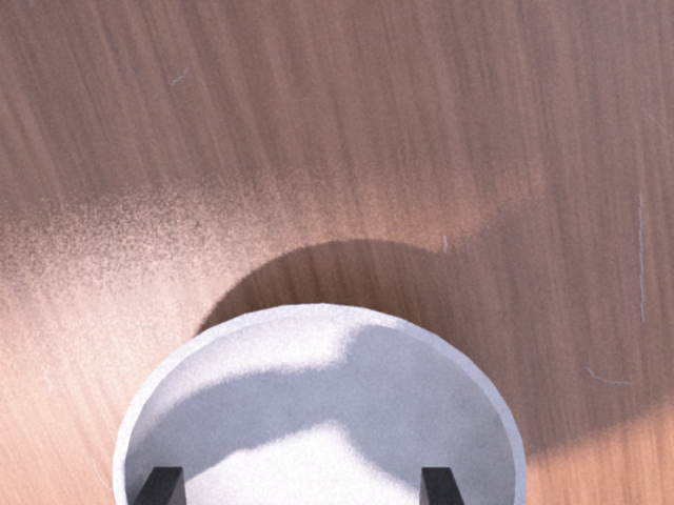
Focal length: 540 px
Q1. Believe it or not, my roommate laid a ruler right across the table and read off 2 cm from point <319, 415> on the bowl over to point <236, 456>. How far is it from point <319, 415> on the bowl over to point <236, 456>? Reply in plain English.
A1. It comes to 2 cm.

